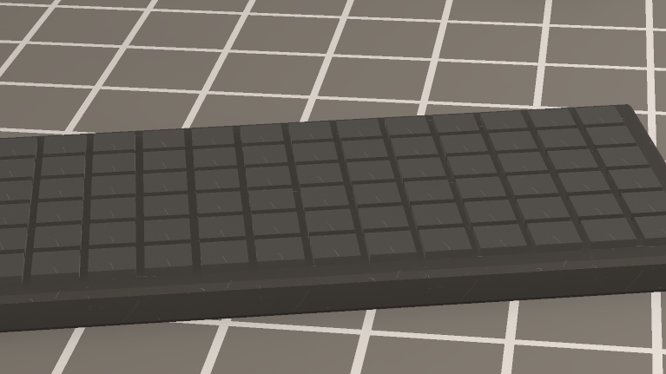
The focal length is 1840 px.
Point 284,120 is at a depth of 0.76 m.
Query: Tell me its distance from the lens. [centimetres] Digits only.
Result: 76
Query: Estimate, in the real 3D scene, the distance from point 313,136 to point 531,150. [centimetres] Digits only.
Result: 8.4
